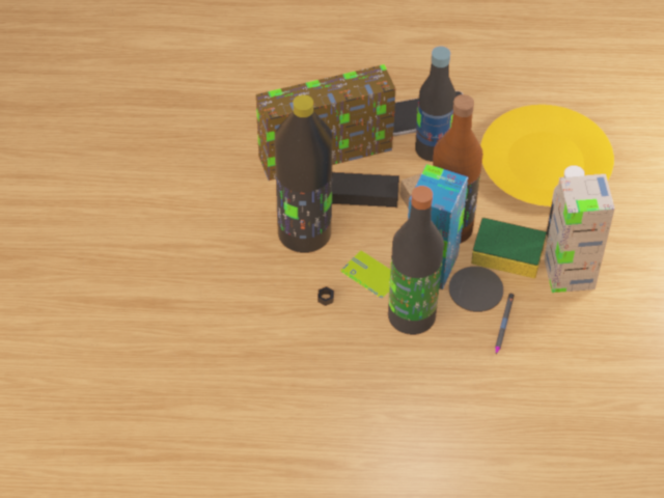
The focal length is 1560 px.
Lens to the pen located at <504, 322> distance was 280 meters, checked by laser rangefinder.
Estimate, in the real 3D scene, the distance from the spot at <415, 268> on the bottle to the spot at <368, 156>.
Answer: Just about 0.4 meters.
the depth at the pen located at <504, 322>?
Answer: Roughly 2.43 meters. The 280 meters figure must have the wrong number or unit.
